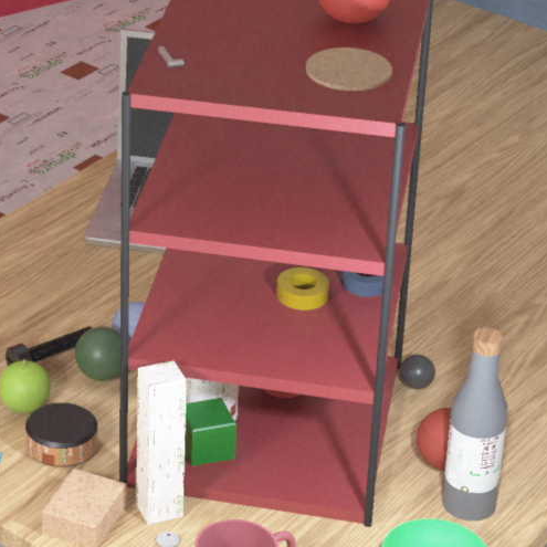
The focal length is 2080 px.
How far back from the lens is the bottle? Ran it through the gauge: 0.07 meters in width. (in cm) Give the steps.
True size = 7.0 cm (given)
Opposite edges: (451, 421), (505, 427)
Size in pixels = √((505 − 451)² + (427 − 421)²) = 54 px
Distance = focal length × true size / size in pixels = 2080 × 7.0 / 54 = 269.6 cm
